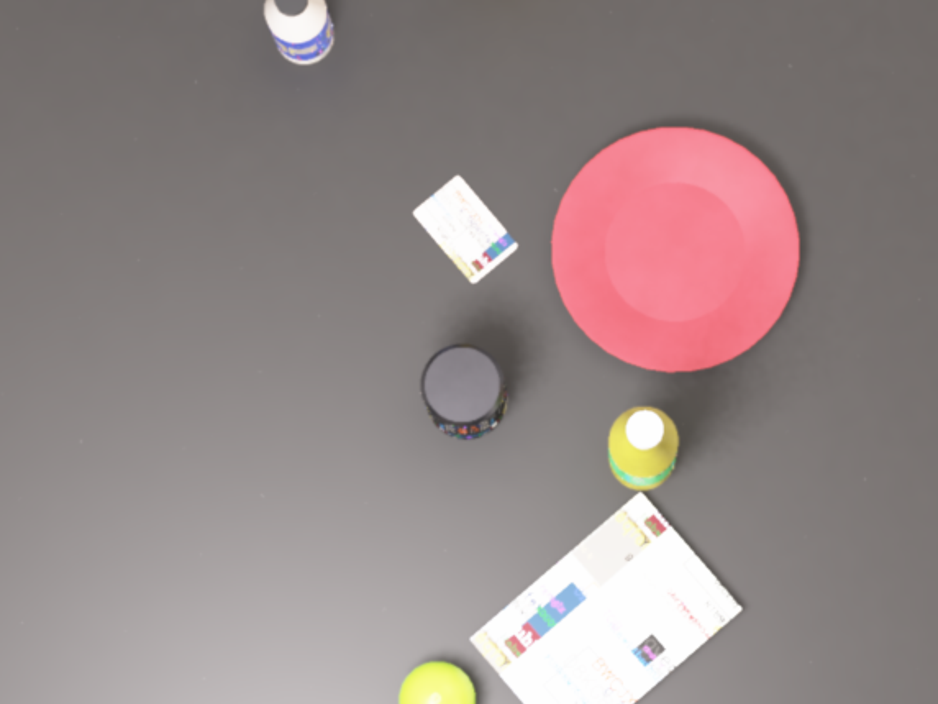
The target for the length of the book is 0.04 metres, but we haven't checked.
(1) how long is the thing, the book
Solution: 0.2 metres
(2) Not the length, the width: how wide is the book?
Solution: 0.14 metres
